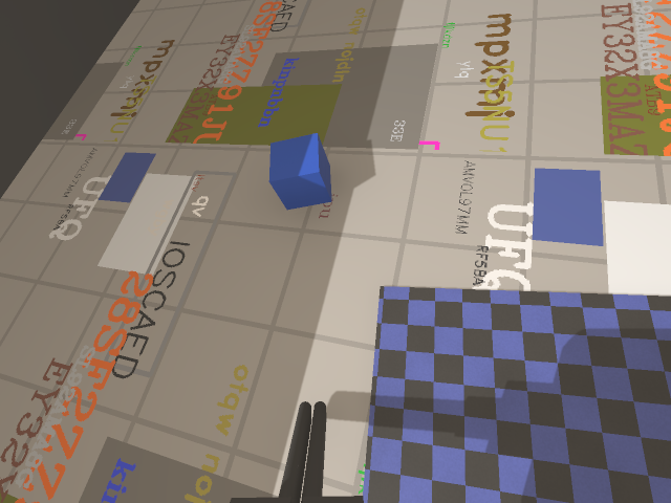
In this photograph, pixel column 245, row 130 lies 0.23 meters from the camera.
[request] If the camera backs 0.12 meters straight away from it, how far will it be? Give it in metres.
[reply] That would be 0.35 meters.
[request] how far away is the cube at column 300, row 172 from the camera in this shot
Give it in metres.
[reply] The camera is 0.173 meters from the cube at column 300, row 172.
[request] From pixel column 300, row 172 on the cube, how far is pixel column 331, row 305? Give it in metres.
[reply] 0.062 meters
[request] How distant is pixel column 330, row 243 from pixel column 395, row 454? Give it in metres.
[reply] I get 0.091 meters.
